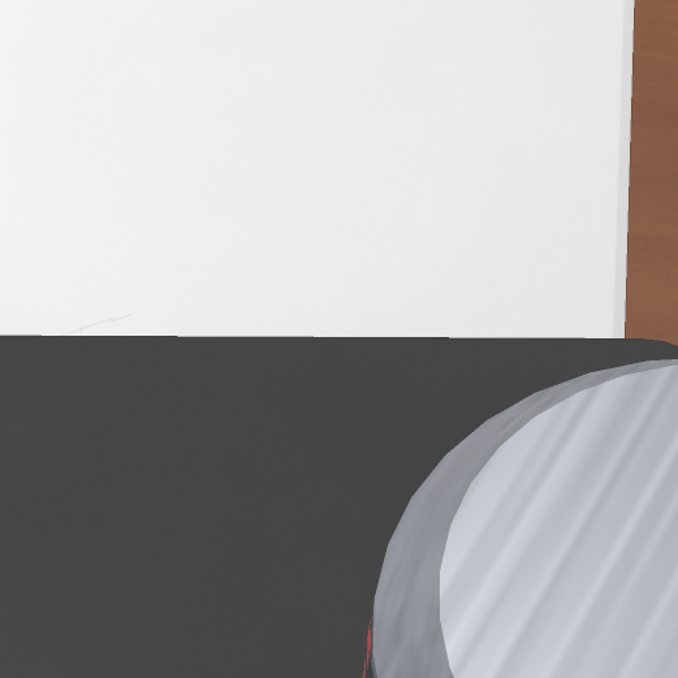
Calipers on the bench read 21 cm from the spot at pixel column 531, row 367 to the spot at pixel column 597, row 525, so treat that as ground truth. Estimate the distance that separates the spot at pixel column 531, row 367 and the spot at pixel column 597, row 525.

The answer is 21 cm.

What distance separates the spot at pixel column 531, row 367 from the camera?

41 cm from the camera.

